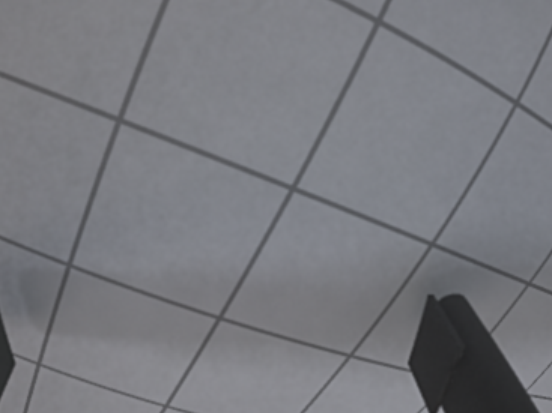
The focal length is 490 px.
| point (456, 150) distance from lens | 10.9cm |
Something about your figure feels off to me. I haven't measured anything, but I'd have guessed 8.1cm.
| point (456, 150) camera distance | 10.9cm |
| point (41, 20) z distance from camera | 8.4cm |
